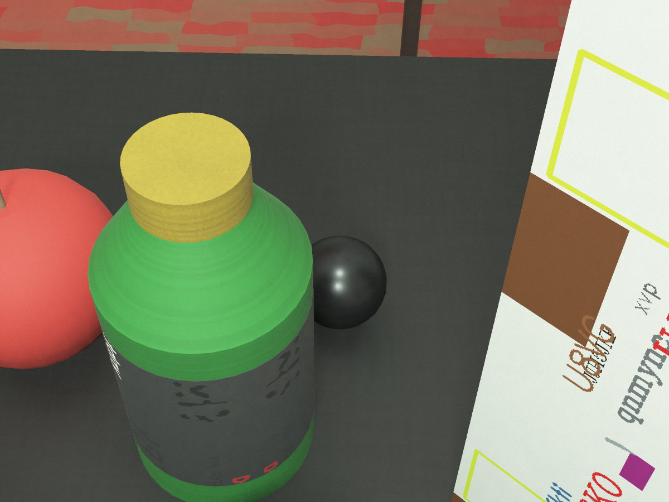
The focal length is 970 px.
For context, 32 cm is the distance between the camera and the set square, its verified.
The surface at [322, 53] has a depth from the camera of 168 cm.
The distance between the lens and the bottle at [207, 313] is 23 cm.
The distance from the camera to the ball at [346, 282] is 32 cm.
